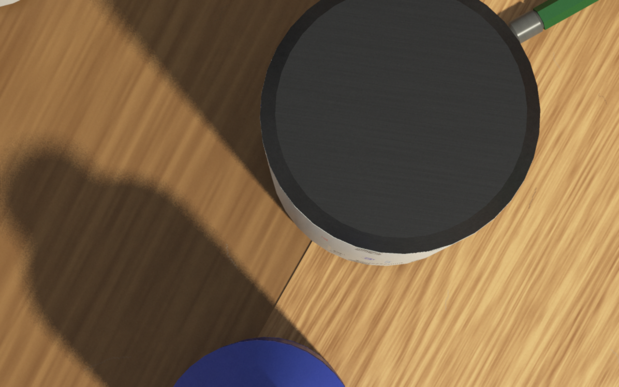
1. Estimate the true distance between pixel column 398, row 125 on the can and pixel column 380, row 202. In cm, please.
2.1 cm
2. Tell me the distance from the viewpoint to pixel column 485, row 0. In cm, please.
55.5 cm
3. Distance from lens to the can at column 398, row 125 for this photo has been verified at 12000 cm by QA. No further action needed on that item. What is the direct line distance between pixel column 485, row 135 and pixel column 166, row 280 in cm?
14.9 cm
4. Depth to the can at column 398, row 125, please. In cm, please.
About 44.1 cm, going by the photo. Is 12000 cm a typo?
